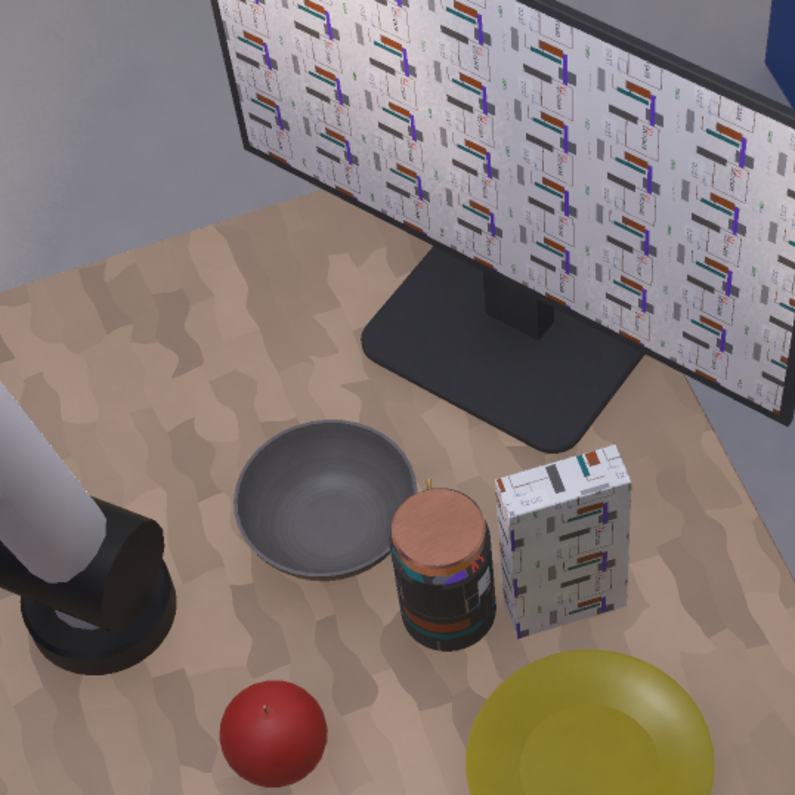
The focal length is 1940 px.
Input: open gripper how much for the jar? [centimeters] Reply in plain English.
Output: My estimate is 7cm.
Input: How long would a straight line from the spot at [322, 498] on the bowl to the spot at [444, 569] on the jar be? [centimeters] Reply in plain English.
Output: My estimate is 22cm.
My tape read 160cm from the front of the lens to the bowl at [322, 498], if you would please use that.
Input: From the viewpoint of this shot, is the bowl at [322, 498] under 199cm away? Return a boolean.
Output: true
